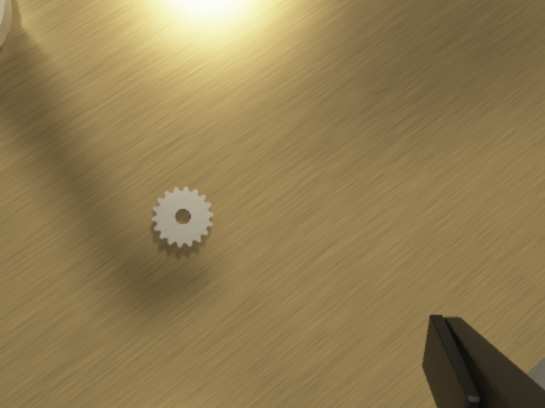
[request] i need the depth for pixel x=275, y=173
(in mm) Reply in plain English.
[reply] 401 mm.
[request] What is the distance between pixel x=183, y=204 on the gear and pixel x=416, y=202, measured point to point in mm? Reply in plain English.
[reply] 172 mm or so.
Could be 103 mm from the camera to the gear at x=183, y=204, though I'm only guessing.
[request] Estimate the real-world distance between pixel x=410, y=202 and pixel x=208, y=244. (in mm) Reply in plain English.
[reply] I'd say 153 mm.
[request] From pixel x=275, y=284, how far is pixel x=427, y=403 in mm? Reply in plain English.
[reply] 140 mm or so.
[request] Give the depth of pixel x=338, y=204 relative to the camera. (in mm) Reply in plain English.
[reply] The depth is 408 mm.
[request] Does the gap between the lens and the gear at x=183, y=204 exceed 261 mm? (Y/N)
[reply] Y
